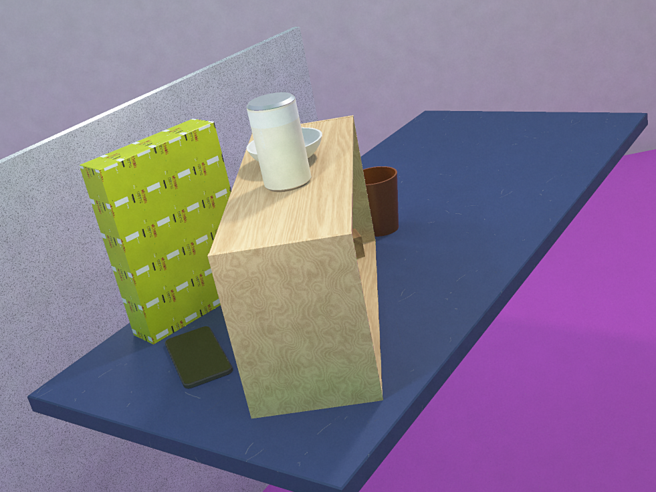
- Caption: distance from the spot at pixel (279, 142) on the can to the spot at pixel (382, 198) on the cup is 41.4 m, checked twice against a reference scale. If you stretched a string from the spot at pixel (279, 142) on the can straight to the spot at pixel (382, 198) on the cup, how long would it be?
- About 41.4 centimeters, going by the photo. Is 41.4 m a typo?
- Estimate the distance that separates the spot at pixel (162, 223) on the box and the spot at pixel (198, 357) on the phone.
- 21.1 centimeters
